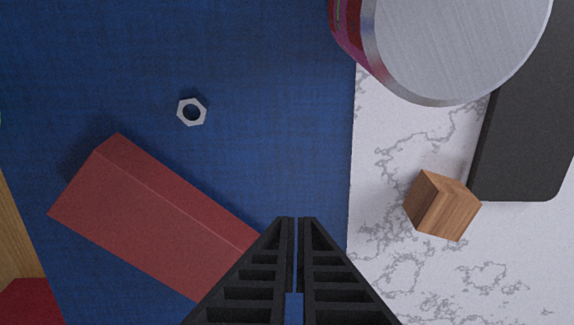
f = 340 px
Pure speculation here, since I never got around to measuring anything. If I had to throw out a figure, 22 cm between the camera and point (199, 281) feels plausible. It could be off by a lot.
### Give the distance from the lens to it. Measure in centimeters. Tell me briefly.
Somewhere near 27.9 cm.

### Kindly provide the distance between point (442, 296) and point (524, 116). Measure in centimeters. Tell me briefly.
Close to 19 cm.

